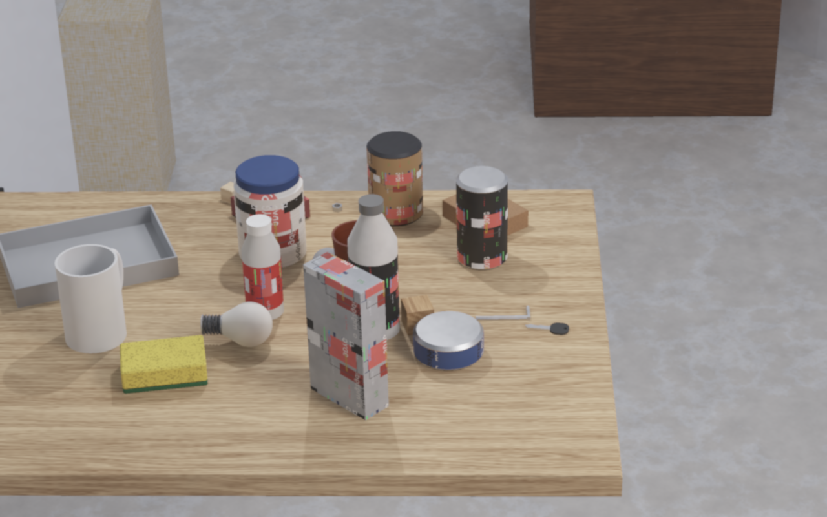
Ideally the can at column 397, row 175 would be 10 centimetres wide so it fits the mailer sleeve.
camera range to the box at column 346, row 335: 216 centimetres.
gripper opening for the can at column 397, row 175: 7 centimetres.
